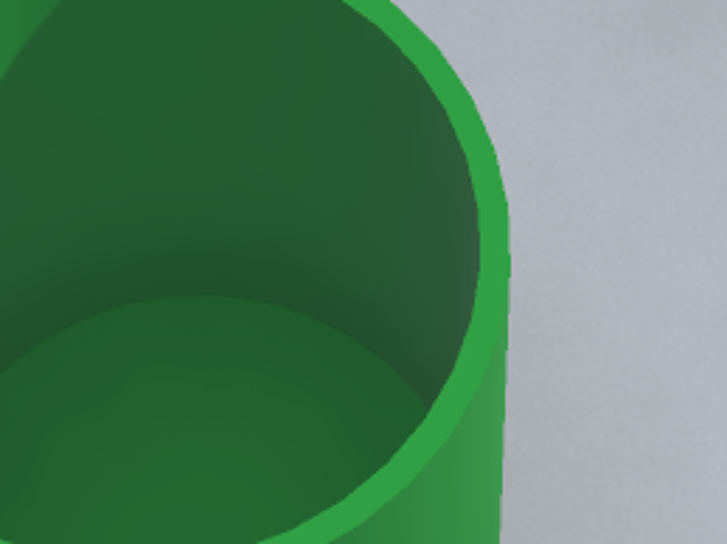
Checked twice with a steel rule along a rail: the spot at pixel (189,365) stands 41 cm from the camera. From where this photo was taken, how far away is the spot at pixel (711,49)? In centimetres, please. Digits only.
42.6
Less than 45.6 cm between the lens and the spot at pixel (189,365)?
yes
